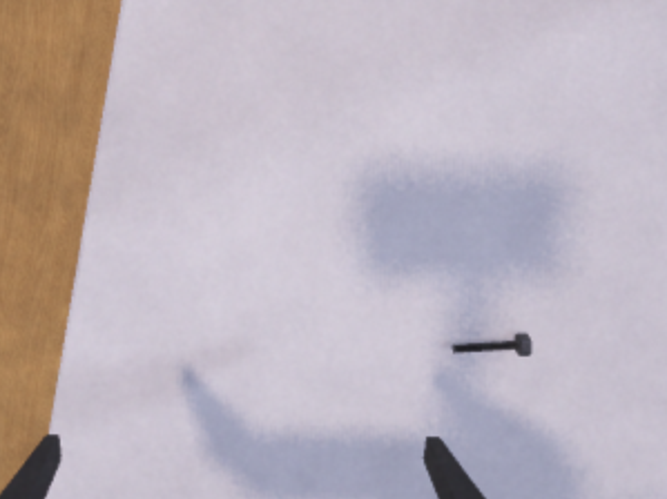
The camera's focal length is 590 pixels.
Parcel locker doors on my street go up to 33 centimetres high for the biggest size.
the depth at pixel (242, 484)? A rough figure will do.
28 centimetres
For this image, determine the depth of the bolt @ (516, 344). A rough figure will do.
26 centimetres
